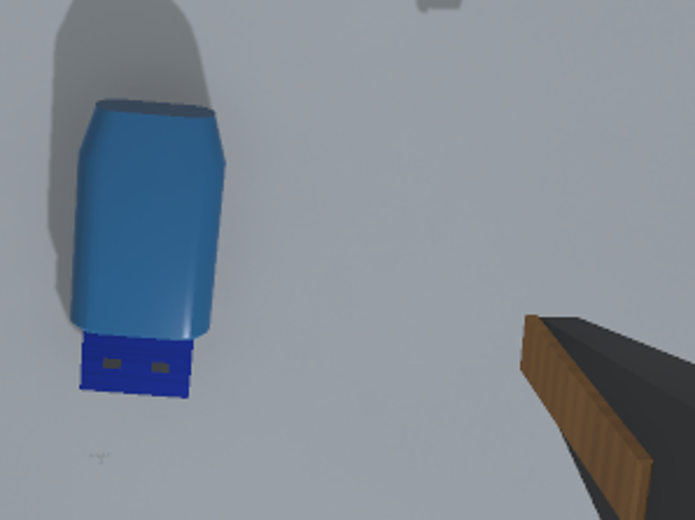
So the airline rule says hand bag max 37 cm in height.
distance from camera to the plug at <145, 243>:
12 cm
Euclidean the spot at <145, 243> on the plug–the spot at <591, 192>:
6 cm
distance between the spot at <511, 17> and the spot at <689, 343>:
5 cm
